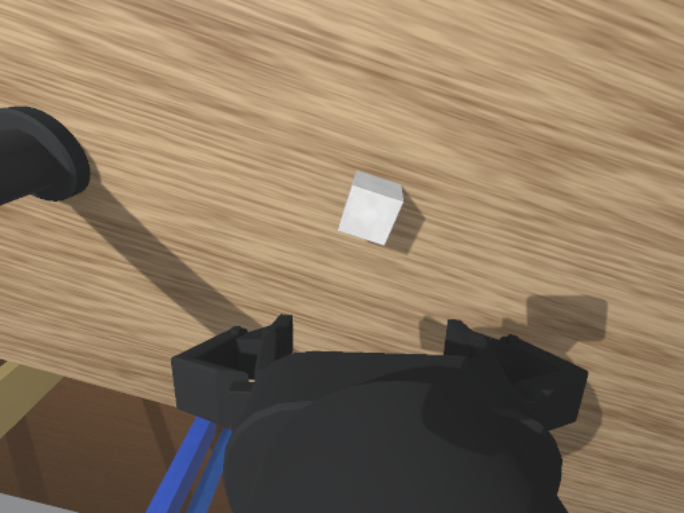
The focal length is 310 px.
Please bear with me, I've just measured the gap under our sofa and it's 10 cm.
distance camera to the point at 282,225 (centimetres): 33
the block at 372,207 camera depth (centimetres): 26
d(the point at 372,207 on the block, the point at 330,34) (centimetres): 13.6
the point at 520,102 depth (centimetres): 24.5
